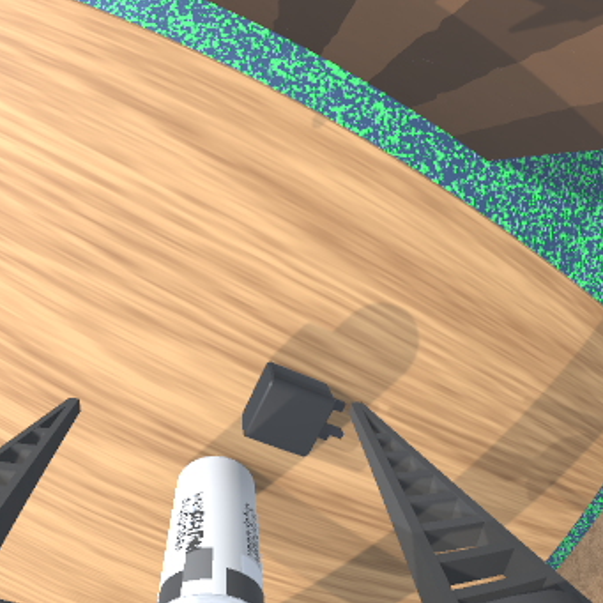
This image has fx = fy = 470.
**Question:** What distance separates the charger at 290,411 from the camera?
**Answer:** Around 268 mm

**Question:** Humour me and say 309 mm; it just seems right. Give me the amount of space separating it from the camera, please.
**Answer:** Around 268 mm

